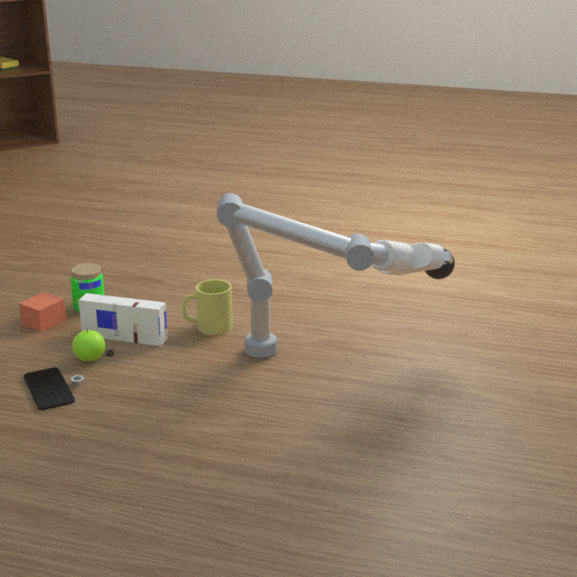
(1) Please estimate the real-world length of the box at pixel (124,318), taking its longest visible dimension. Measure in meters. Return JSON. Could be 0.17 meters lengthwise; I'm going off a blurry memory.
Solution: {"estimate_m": 0.2}
